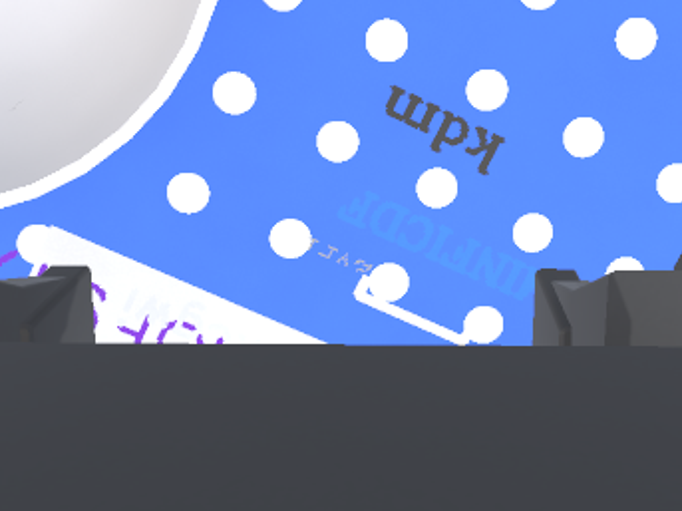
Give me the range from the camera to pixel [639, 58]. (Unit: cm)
26cm.
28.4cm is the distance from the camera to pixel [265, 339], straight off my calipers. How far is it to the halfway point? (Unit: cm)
14.2cm.
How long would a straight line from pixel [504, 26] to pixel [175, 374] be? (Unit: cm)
19.1cm.
